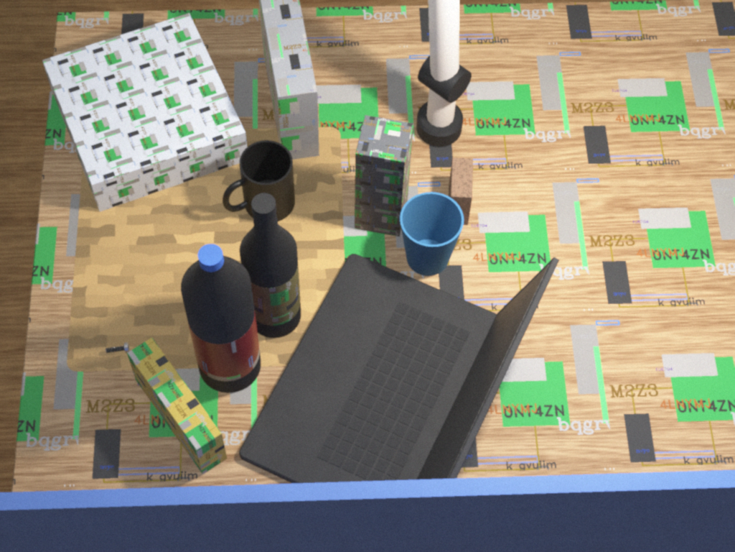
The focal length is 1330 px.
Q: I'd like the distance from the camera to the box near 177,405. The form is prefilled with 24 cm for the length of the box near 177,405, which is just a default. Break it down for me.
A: Physical size ≈ 18.9 cm
Endpoints: (136, 347), (218, 463)
Size in pixels = √((218 - 136)² + (463 - 347)²) = 142 px
Depth = focal length × physical size / size in pixels = 1330 × 18.9 / 142 = 177.0 cm
